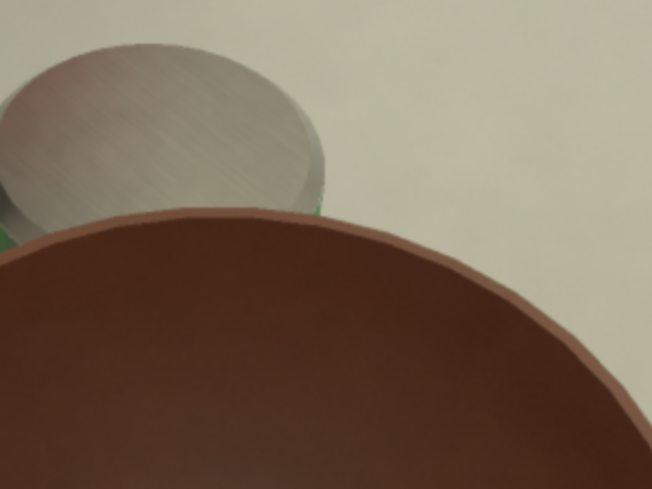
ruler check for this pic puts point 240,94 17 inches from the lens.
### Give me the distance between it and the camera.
The camera is 17 inches from point 240,94.

